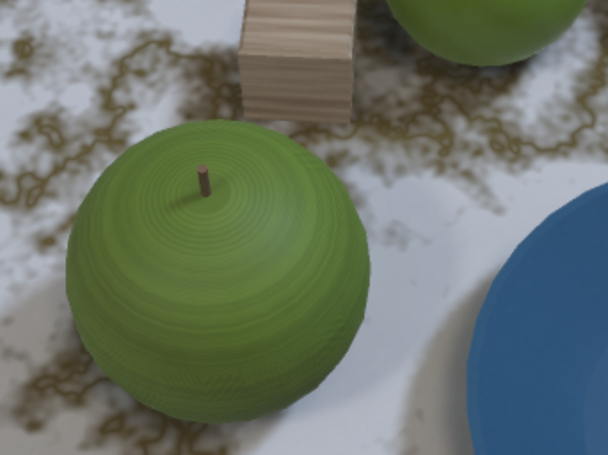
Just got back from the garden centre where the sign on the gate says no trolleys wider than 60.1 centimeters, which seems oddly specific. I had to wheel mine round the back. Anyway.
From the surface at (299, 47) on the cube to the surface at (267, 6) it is 2 centimeters.
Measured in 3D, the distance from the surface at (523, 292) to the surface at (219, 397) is 9.6 centimeters.
